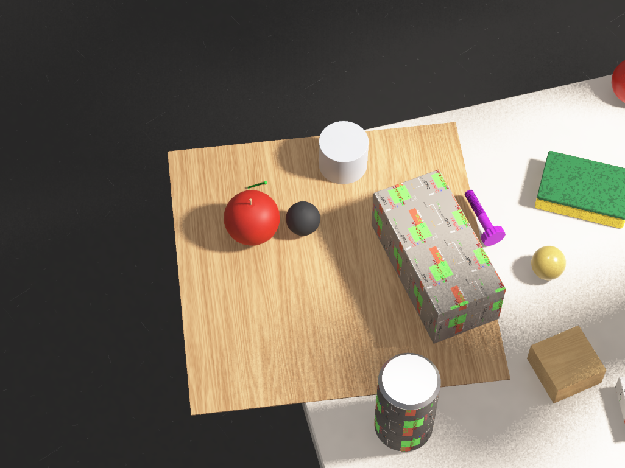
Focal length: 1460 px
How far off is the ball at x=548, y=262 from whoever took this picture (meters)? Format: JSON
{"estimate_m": 1.7}
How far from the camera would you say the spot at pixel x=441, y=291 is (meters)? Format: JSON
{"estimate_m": 1.64}
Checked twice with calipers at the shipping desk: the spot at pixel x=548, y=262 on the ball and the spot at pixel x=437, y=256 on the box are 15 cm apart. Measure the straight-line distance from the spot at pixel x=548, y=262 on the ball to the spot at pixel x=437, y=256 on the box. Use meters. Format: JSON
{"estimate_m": 0.15}
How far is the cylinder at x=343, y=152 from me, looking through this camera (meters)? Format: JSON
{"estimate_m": 1.91}
